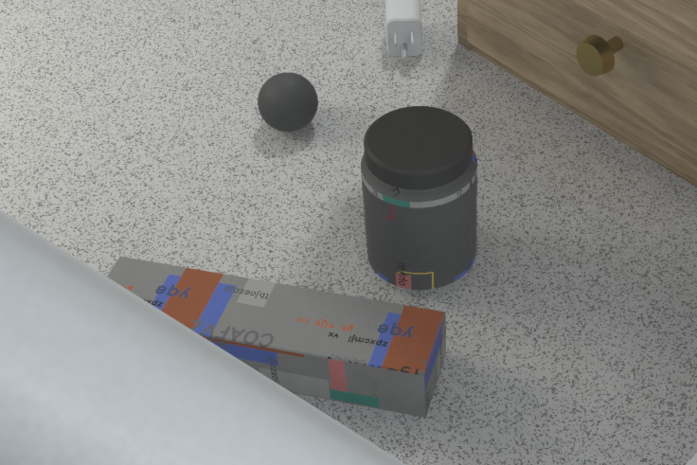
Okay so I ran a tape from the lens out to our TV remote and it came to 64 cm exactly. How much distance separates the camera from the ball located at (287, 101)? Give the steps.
Real span ≈ 4.2 cm
Edge pixels: (258, 101), (317, 101)
Apparent span = 317 − 258 = 59 px
Focal length ≈ 1190 px
Distance from the camera = focal length × real span ÷ apparent span = 1190 × 4.2 ÷ 59 = 84.7 cm
